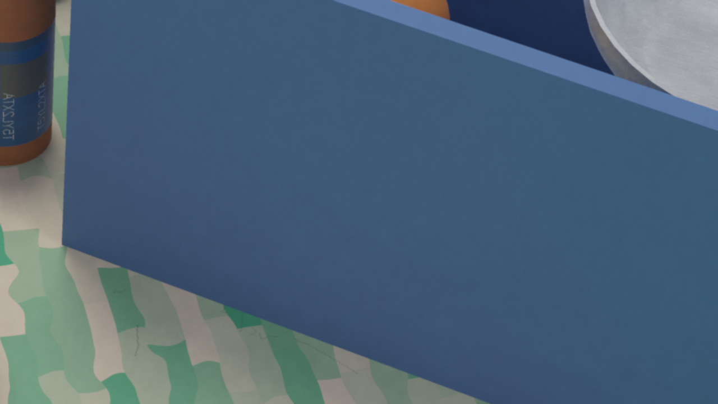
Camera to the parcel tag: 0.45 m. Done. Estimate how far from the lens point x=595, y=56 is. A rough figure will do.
The depth of point x=595, y=56 is 1.13 m.
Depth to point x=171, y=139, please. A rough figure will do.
In camera coordinates, point x=171, y=139 has a depth of 0.9 m.
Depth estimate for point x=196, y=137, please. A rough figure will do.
The camera is separated from point x=196, y=137 by 0.89 m.
